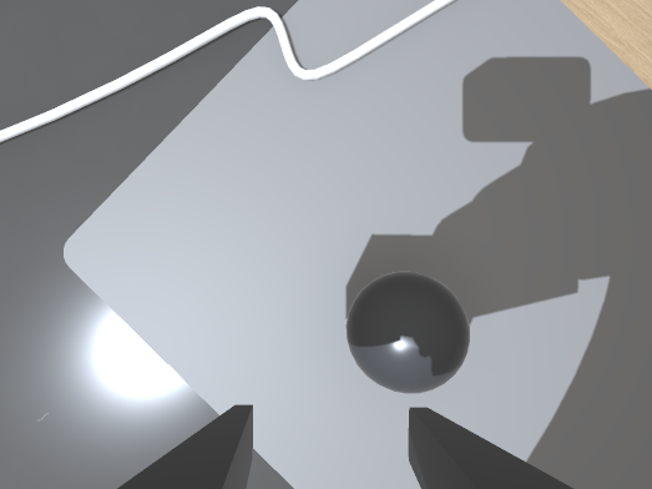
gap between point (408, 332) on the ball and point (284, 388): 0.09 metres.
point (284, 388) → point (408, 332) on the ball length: 0.09 metres
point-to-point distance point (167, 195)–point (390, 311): 0.14 metres
